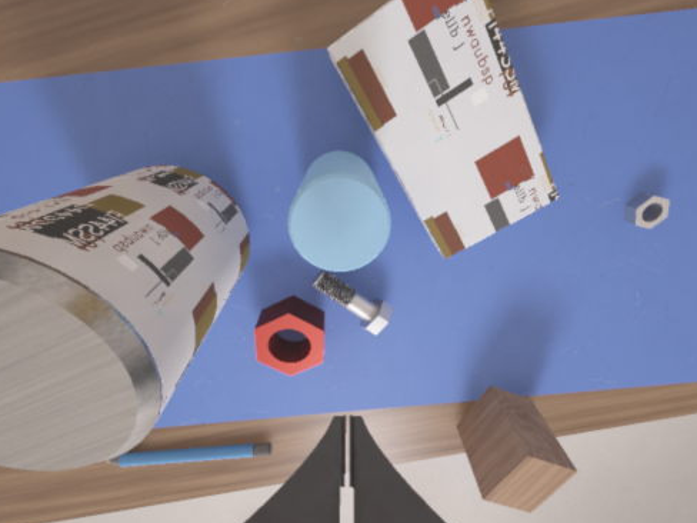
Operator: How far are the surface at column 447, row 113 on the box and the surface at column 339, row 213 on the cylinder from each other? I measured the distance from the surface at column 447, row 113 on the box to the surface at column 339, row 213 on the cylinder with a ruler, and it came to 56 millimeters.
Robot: 56 millimeters.
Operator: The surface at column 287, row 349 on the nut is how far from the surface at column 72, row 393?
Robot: ~112 millimeters.
